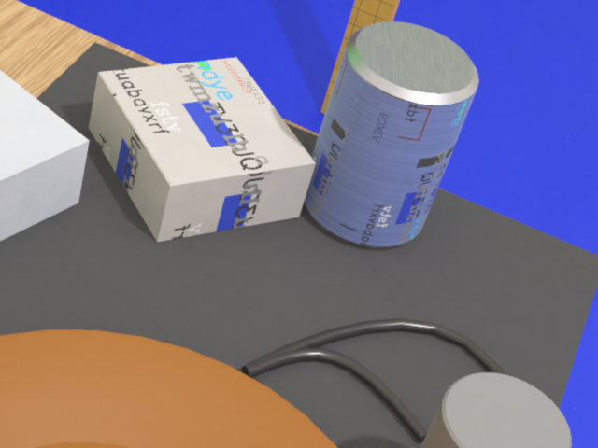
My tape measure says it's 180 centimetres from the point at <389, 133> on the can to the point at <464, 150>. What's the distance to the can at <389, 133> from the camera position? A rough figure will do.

It's 85 centimetres away.

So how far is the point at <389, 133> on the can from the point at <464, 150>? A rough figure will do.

You said it's 180 centimetres.

